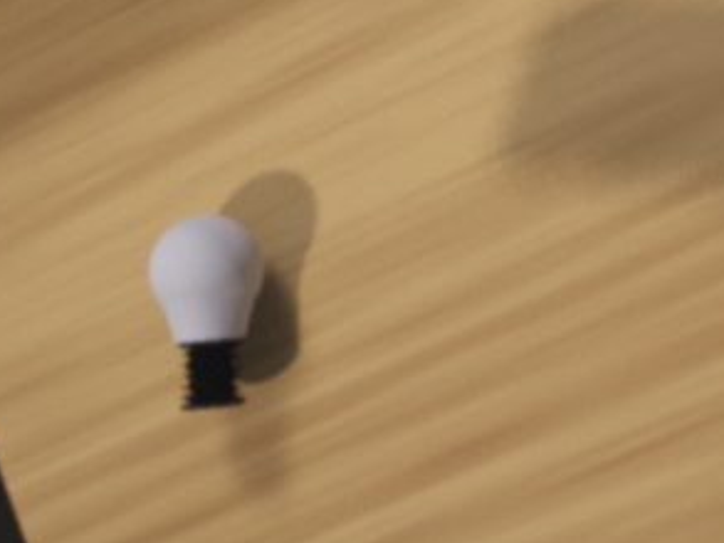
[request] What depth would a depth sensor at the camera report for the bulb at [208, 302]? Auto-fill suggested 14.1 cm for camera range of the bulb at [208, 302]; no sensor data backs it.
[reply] It's about 17.5 cm away.
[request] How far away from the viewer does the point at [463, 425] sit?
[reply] Depth: 17.7 cm.
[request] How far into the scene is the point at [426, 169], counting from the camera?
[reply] Close to 18.1 cm.
